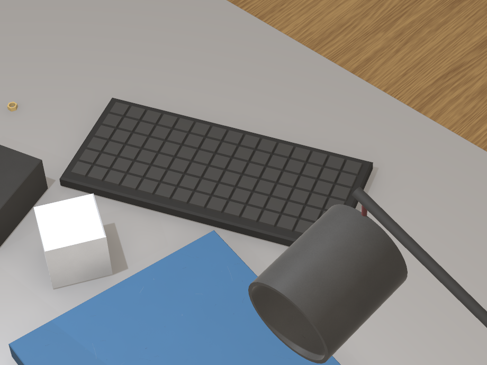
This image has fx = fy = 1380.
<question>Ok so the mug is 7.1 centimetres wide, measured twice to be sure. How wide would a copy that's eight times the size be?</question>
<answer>56.8 centimetres</answer>
